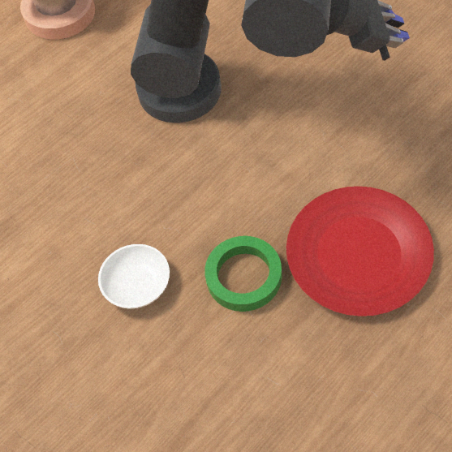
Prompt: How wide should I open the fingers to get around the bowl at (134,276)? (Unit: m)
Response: Somewhere near 0.099 m.

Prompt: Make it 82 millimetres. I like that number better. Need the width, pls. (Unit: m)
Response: roughly 0.099 m

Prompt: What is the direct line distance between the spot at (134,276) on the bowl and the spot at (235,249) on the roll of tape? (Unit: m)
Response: Around 0.152 m.

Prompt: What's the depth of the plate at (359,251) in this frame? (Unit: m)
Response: 1.198 m from the camera.

